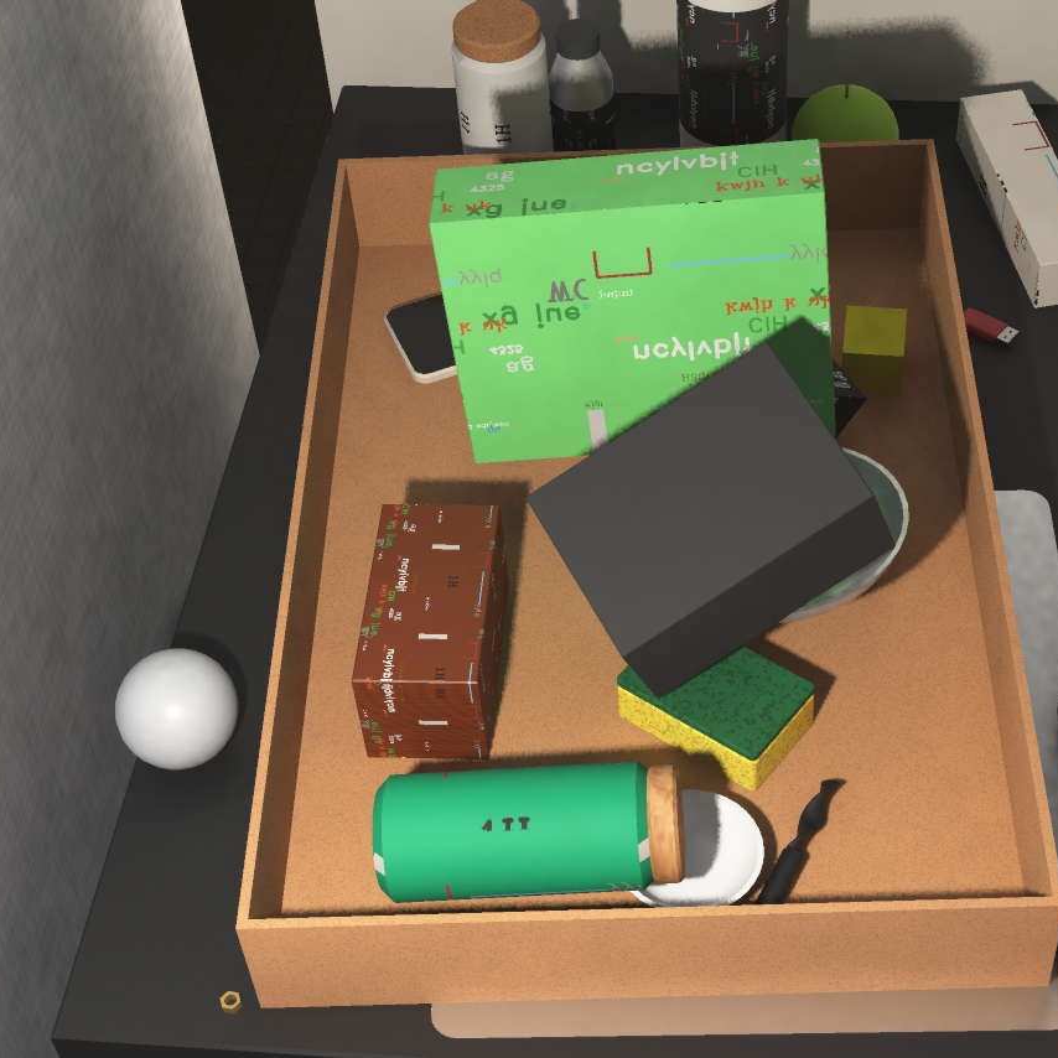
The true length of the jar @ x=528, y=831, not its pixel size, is 15.5 centimetres.
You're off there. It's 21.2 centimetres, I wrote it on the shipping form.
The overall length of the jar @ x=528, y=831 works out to 21.2 centimetres.
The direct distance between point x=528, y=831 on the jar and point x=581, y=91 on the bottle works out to 82.2 centimetres.
